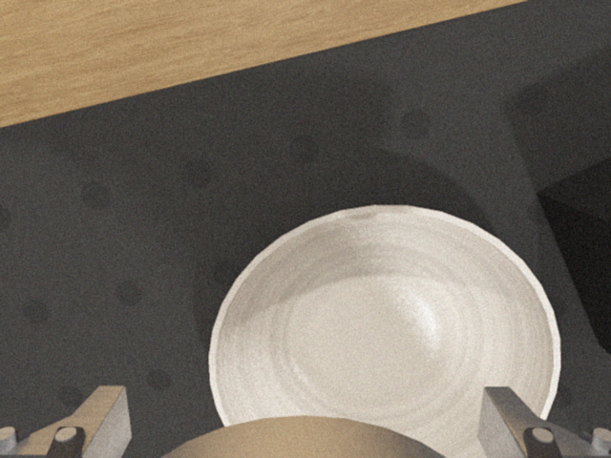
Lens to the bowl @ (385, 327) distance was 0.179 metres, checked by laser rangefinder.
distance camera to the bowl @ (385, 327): 0.179 metres
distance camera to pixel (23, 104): 0.807 metres
